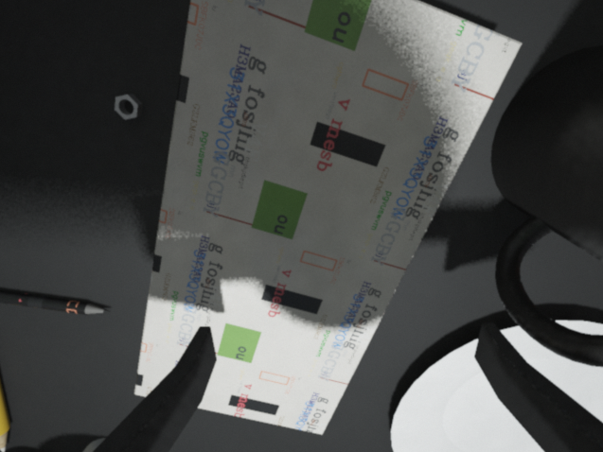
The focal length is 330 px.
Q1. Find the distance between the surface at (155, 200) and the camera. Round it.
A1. 0.18m.

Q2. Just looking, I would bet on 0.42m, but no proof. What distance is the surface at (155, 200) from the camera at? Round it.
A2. 0.18m.

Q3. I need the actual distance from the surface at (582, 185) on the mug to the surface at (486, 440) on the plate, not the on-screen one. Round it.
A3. 0.22m.

